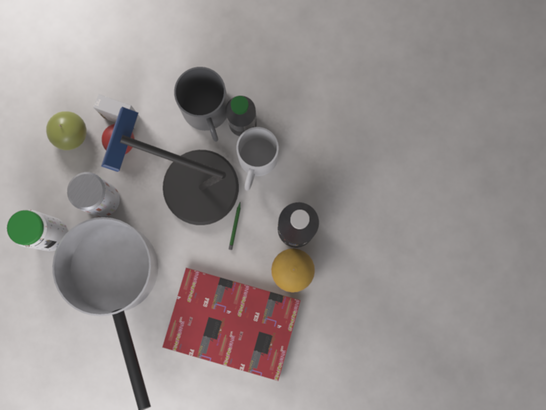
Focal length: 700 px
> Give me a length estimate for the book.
0.22 m.
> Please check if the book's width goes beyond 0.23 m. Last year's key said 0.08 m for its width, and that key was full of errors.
No.
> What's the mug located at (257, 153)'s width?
0.07 m.
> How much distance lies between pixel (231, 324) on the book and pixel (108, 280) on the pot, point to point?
0.24 m.
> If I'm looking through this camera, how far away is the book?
1.27 m.
